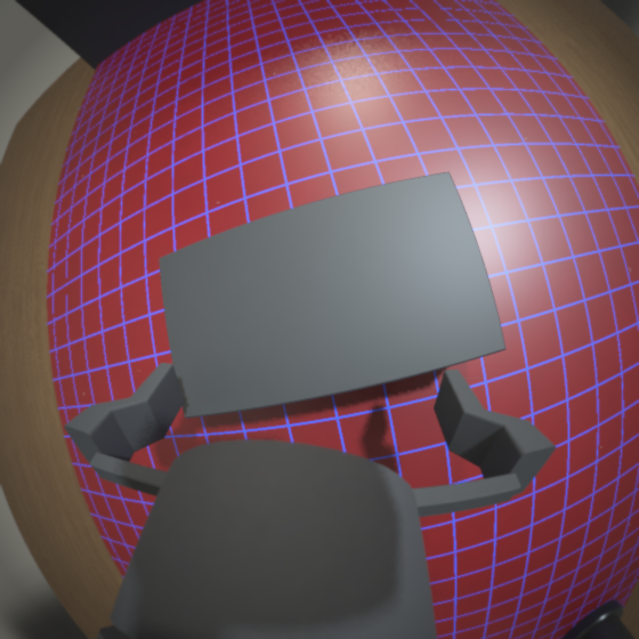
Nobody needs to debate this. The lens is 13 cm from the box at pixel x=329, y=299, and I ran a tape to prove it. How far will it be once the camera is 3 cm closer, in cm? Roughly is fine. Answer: 10 cm
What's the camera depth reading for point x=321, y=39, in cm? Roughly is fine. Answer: approx. 21 cm
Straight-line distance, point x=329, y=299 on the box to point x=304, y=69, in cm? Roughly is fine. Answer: approx. 25 cm
